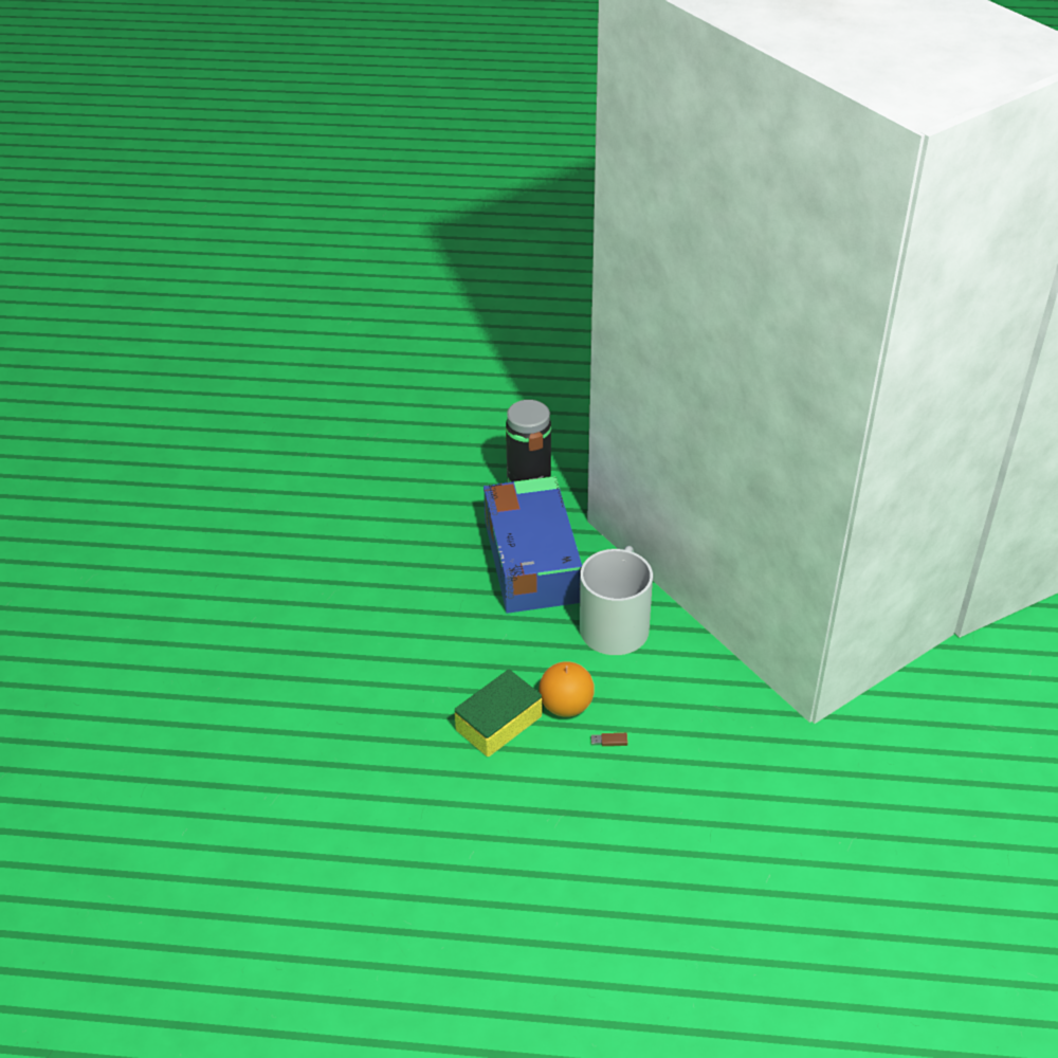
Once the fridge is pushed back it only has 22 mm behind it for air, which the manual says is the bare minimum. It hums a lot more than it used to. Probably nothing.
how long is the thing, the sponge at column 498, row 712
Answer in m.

0.1

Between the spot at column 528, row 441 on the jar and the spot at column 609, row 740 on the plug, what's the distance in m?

0.43

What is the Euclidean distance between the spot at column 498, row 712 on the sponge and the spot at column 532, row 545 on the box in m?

0.25

